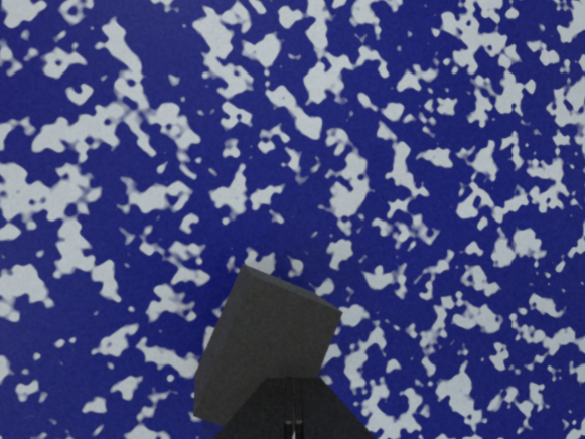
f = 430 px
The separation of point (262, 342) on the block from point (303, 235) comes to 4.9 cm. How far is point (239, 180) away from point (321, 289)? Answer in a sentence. It comes to 5.1 cm.
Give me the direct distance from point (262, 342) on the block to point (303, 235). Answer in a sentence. It comes to 4.9 cm.
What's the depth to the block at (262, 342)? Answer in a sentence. That's 12.2 cm.
